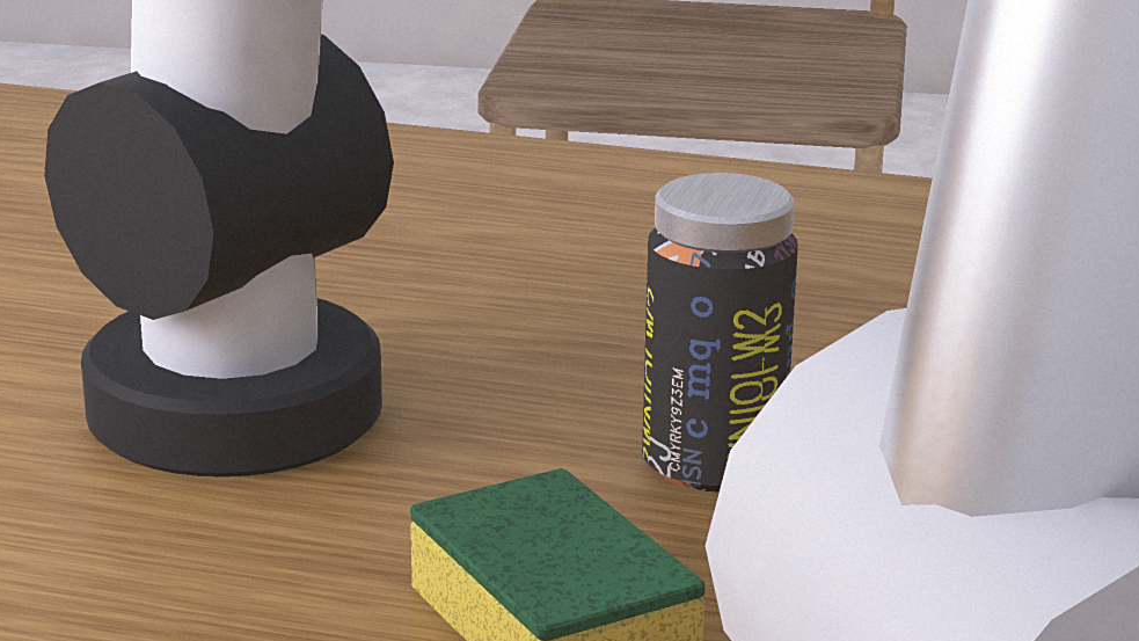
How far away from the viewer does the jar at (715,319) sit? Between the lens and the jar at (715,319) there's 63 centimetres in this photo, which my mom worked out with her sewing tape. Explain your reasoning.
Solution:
Distance = 63.0 cm (as stated)
No estimate is needed, so the answer is 63.0 cm.
